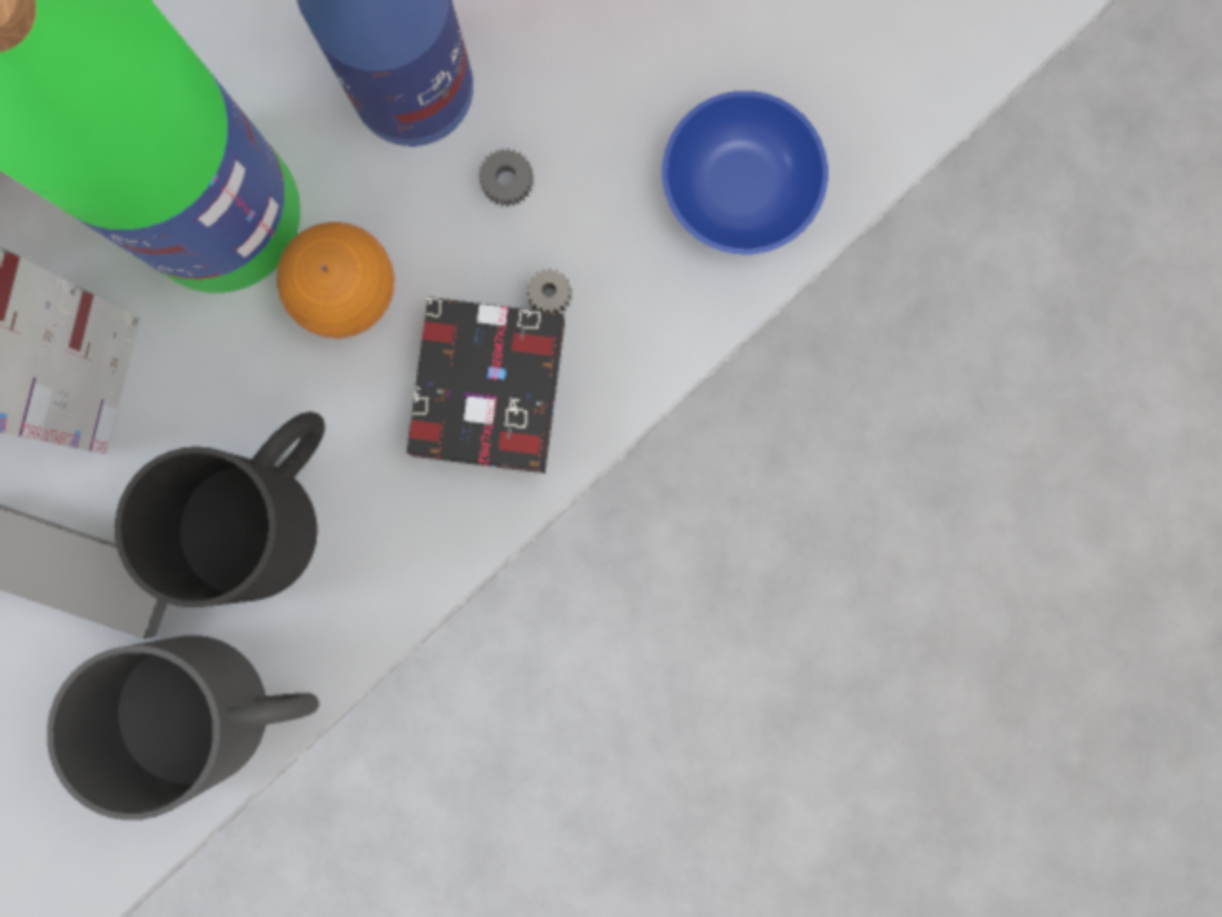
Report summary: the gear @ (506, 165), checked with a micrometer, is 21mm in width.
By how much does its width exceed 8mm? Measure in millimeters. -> 13mm.
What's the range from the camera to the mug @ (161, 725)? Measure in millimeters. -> 586mm.
